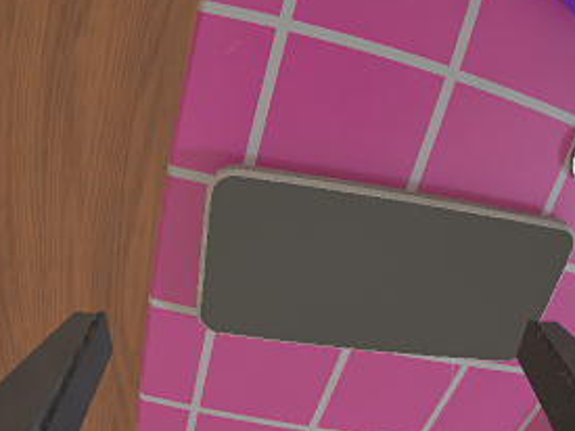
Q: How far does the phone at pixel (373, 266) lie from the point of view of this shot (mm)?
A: 186 millimeters
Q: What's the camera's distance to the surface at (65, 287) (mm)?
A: 937 millimeters
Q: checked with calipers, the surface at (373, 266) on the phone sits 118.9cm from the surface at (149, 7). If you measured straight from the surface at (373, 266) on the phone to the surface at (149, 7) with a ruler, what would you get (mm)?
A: 1189 millimeters
